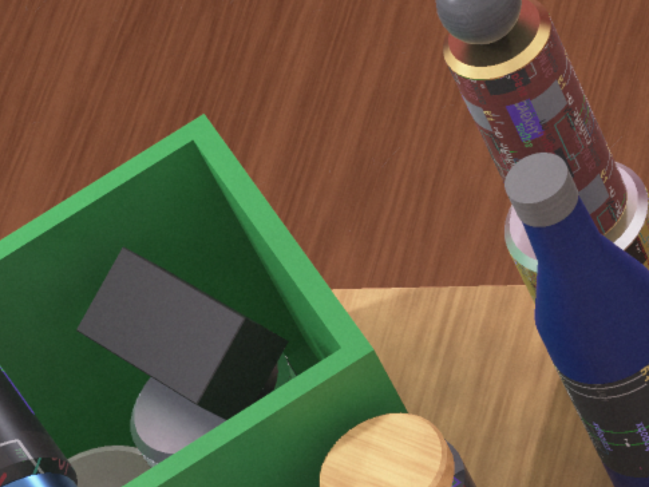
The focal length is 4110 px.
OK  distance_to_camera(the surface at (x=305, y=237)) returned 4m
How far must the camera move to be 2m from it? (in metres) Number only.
2
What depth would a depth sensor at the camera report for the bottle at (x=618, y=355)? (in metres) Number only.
2.2
